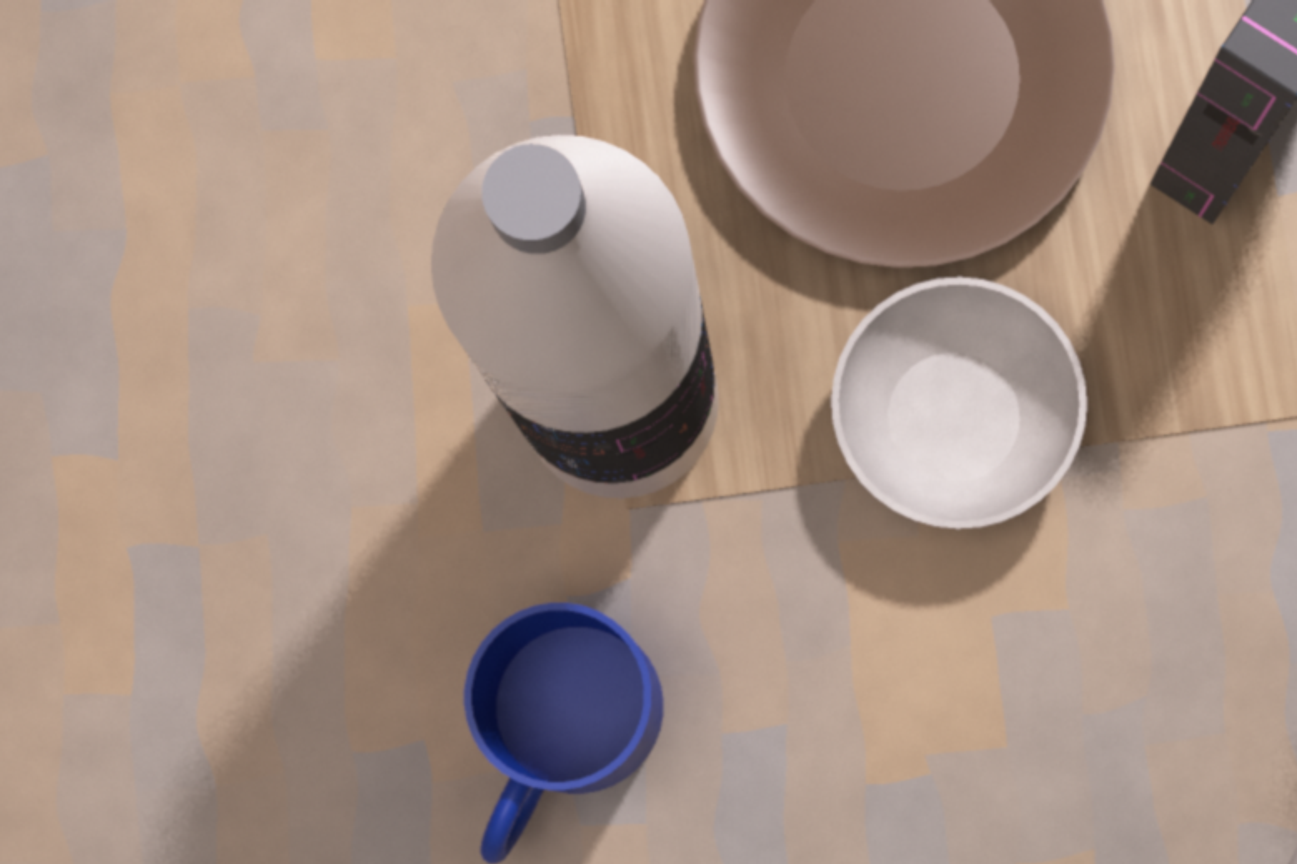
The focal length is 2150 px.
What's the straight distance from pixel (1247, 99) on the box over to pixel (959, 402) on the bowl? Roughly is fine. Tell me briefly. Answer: Approximately 19cm.
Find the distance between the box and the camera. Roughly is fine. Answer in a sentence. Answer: The camera is 83cm from the box.
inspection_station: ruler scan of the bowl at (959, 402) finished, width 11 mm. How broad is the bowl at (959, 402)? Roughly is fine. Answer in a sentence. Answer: That 11 mm doesn't fit this picture. I'd estimate 11cm.
